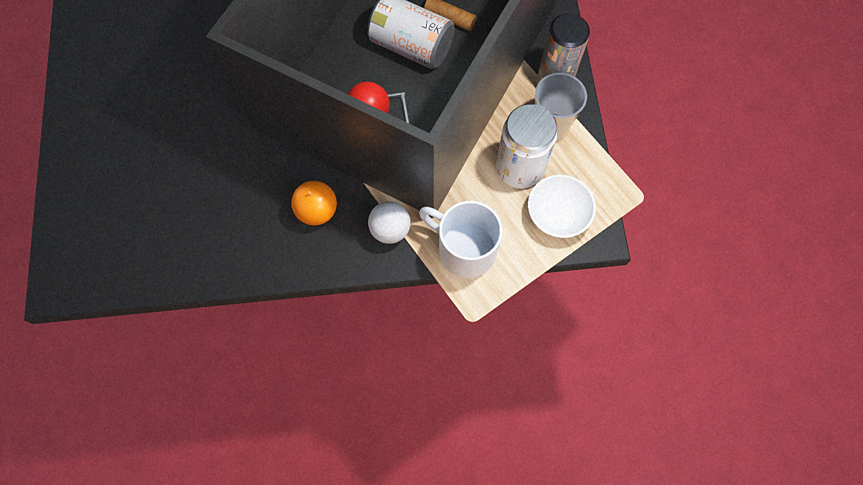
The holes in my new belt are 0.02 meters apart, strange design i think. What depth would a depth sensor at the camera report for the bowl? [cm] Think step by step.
Physical span ≈ 9.0 cm
Endpoints: (528, 206), (595, 206)
Span in pixels = 595 − 528 = 67 px
Focal length ≈ 690 px
Distance from the camera = focal length × physical span / span in pixels = 690 × 9.0 / 67 = 92.7 cm
